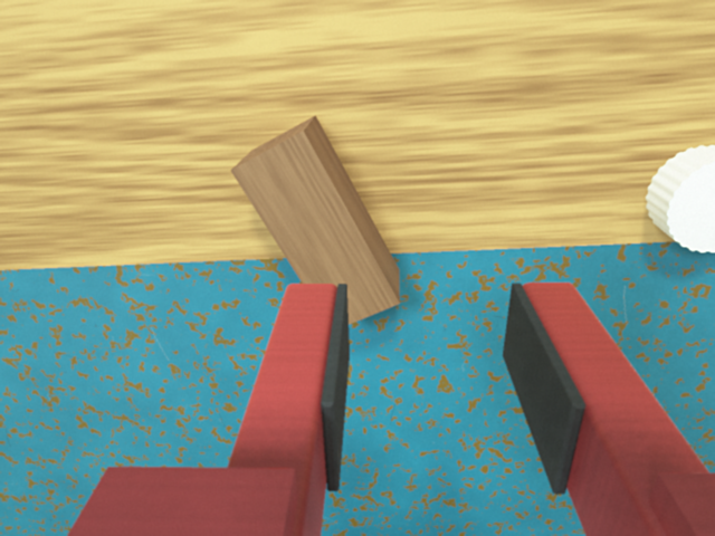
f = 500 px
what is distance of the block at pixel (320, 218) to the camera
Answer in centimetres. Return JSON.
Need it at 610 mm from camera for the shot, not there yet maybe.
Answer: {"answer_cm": 20.8}
